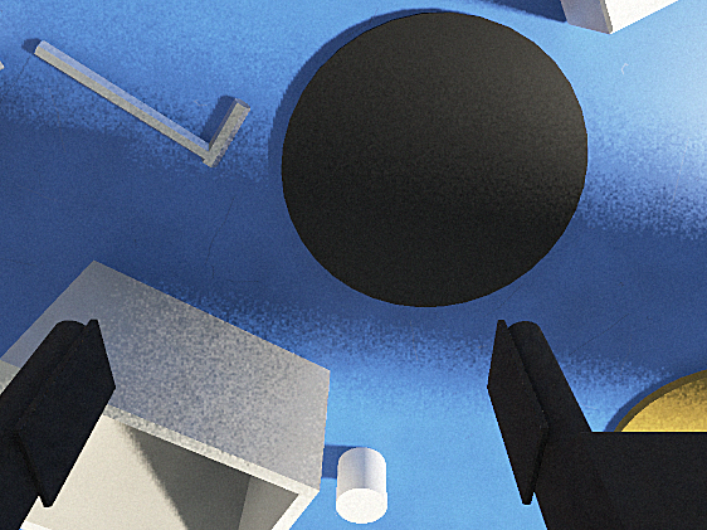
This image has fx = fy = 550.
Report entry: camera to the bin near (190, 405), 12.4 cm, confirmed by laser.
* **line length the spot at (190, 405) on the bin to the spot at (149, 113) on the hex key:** 6.6 cm.
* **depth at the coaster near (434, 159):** 12.8 cm.
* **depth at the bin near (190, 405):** 12.4 cm.
